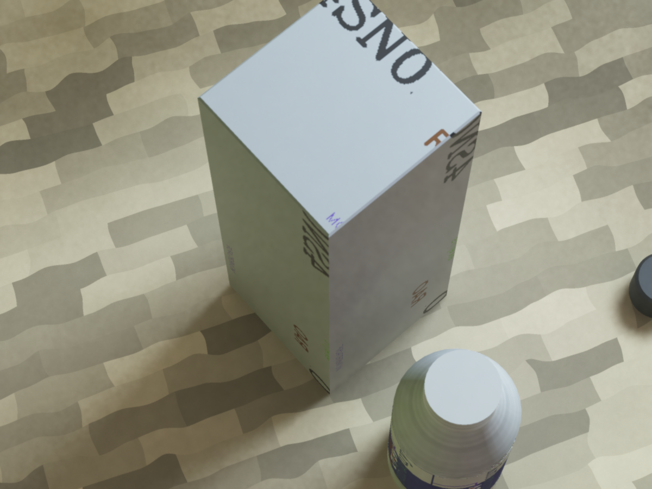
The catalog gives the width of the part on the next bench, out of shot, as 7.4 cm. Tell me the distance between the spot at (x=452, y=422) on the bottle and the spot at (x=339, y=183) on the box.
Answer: Around 11.8 cm.
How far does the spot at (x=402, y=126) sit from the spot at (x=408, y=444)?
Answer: Roughly 14.9 cm in a straight line.
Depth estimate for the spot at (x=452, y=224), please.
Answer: It's about 69.6 cm away.
